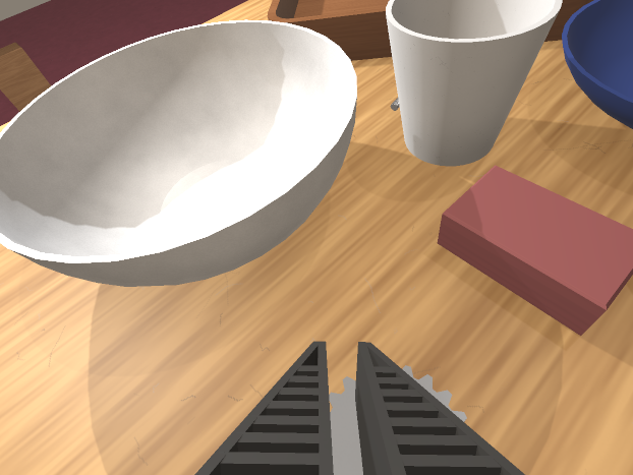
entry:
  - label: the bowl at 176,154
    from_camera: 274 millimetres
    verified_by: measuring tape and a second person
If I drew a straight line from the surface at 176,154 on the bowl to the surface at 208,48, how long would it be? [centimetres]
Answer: 7.7 centimetres.
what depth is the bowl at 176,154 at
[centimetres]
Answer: 27.4 centimetres.
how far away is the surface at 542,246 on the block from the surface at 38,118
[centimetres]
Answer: 28 centimetres.
